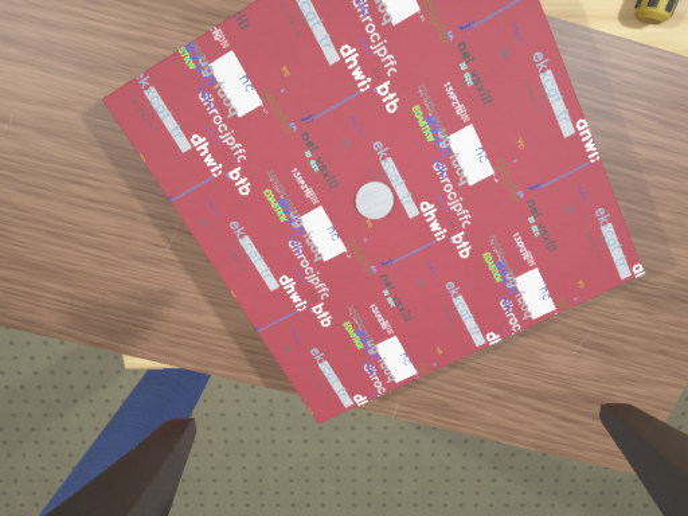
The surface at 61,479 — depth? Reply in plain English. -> Around 59.2 in.
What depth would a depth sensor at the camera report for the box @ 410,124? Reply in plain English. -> Maybe 10.9 in.
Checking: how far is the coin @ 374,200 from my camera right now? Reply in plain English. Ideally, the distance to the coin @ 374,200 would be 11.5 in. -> Estimated at 11.3 in.
